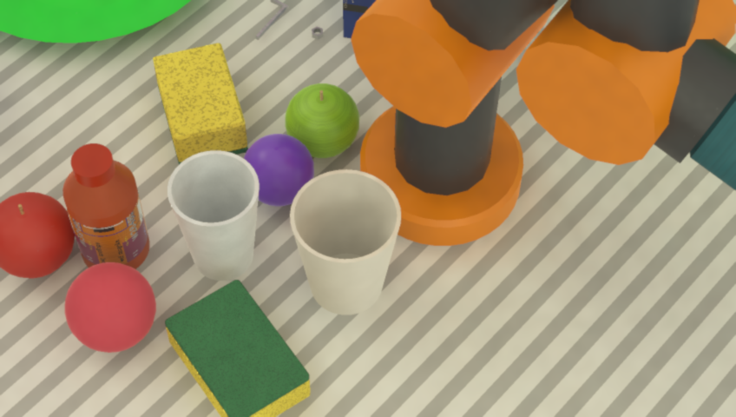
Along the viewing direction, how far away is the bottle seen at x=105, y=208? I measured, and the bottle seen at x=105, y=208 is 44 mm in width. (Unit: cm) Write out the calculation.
Physical size = 4.4 cm (as stated)
Endpoints: (70, 216), (139, 199)
Size in pixels = sqrt((139 - 70)^2 + (216 - 199)^2) = 71 px
Focal length ≈ 1400 px
Distance from the camera = focal length * physical size / size in pixels = 1400 * 4.4 / 71 = 86.8 cm
